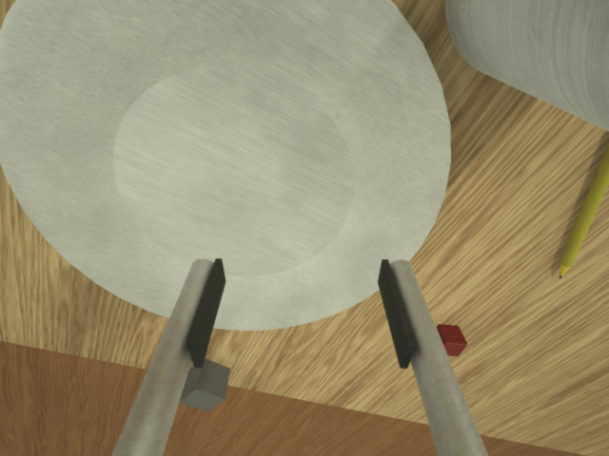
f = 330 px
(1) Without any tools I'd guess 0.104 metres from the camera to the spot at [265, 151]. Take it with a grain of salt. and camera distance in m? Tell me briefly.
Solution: Roughly 0.189 metres from the viewpoint.
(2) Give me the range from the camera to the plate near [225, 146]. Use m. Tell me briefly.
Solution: 0.186 metres.
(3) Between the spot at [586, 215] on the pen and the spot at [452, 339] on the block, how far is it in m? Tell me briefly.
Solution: approx 0.14 metres
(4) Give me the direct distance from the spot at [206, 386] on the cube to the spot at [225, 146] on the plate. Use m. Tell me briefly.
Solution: 0.231 metres
